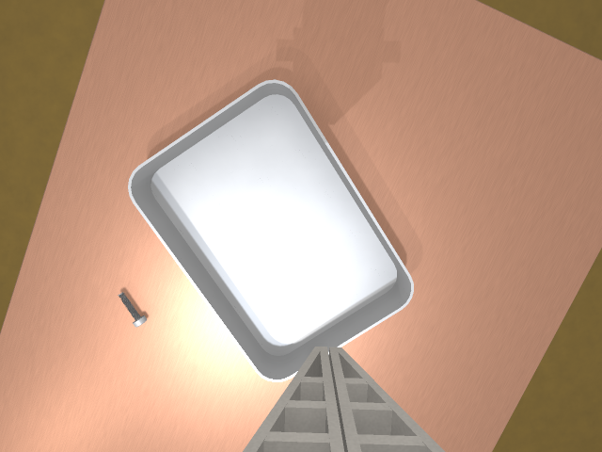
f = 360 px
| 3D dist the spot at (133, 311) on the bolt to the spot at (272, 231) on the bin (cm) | 19.2 |
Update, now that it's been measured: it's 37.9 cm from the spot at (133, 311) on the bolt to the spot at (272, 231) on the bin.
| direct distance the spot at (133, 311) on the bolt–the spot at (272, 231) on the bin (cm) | 37.9 |
